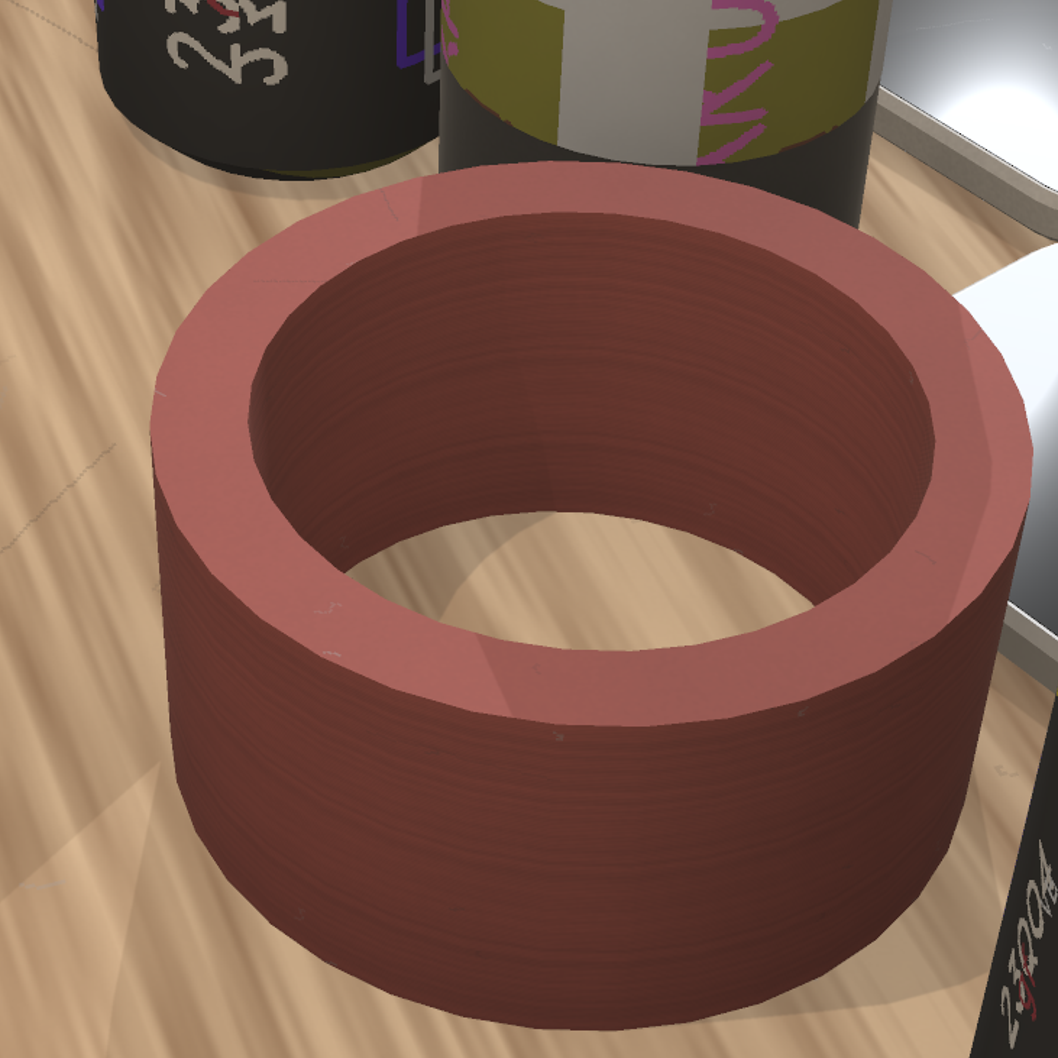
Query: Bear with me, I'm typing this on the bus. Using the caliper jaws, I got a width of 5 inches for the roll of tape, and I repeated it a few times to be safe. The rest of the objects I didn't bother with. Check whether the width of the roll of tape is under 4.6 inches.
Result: no
